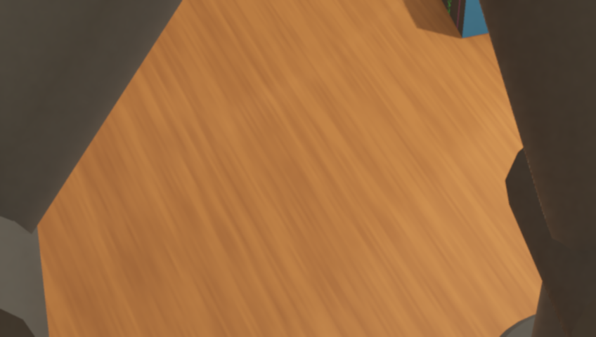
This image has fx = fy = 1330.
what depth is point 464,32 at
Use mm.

841 mm

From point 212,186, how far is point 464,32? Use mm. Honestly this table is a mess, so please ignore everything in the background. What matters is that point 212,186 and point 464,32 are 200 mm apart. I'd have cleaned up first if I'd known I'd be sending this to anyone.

200 mm

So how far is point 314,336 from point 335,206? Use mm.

91 mm

